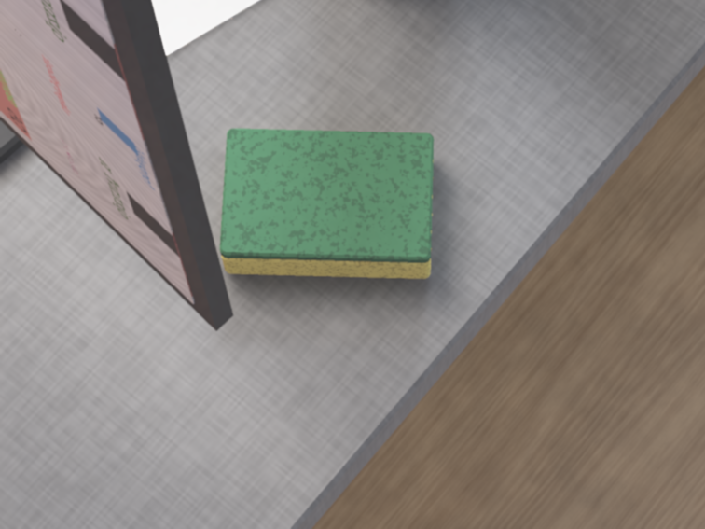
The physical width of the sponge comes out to 0.059 meters.
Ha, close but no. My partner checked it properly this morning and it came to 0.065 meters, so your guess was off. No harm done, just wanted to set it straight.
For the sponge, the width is 0.065 meters.
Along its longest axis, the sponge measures 0.093 meters.
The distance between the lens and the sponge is 0.951 meters.
